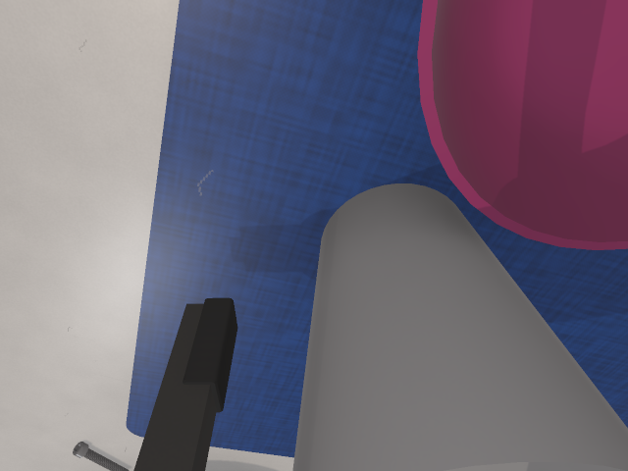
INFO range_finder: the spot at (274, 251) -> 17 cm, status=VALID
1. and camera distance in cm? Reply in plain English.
17 centimeters, going by the figure you gave.
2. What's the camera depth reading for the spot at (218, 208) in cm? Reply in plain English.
15.7 centimeters.
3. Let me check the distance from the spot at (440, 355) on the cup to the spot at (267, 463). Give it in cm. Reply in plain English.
22.9 centimeters
